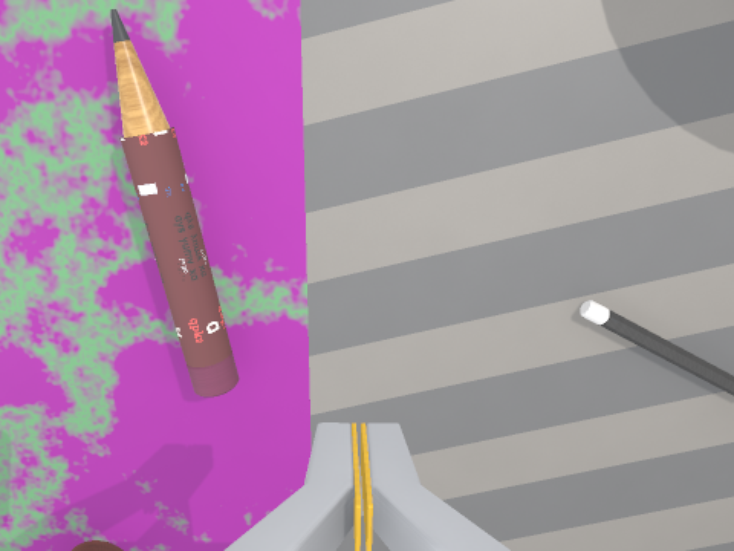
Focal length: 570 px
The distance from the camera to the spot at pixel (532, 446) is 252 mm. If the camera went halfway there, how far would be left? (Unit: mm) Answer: 126 mm
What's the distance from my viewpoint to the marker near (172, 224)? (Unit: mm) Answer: 188 mm
